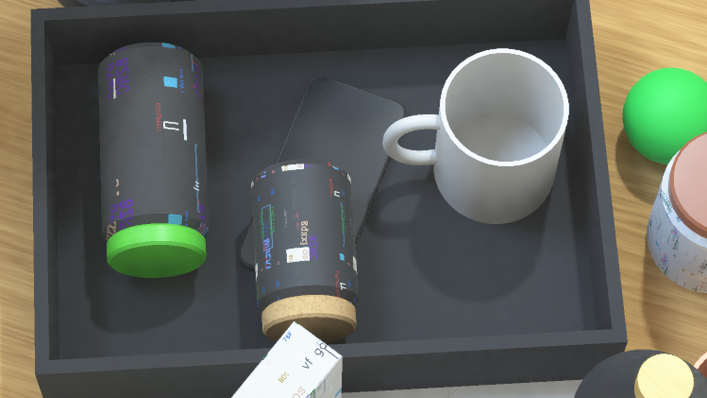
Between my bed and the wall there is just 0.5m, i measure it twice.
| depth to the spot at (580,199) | 1.7m. |
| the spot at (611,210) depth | 1.6m. |
